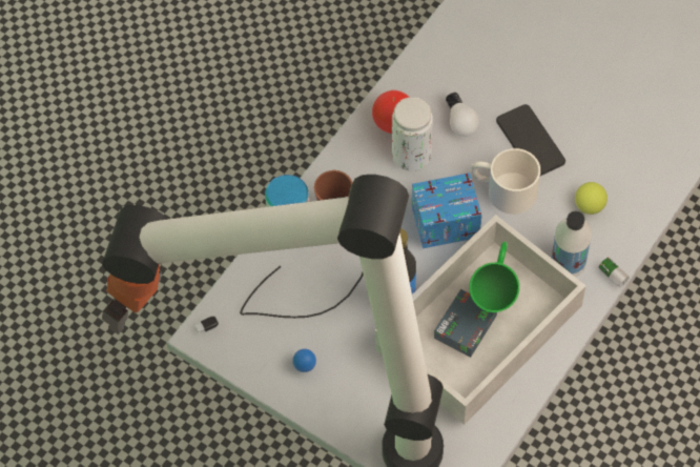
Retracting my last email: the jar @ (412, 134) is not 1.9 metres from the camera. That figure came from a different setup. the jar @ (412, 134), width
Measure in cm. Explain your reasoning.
Depth ≈ 327.8 cm
Opposite edges: (392, 134), (431, 134)
Apparent size = 431 − 392 = 39 px
Focal length ≈ 1900 px
Real size = depth × apparent size ÷ focal length = 327.8 × 39 ÷ 1900 = 6.7 cm
